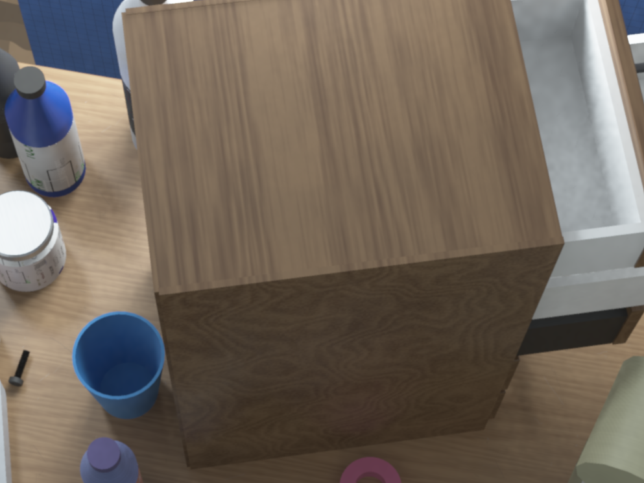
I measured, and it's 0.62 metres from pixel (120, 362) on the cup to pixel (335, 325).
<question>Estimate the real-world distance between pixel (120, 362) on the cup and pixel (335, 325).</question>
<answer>0.62 metres.</answer>
